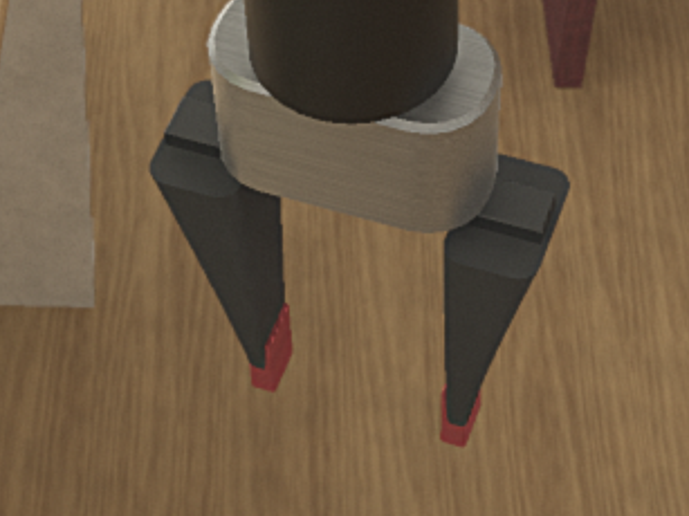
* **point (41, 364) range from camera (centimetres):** 193.3
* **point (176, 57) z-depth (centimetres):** 226.1
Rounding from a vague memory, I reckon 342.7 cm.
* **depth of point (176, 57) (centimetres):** 226.1
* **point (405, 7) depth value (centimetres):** 47.9
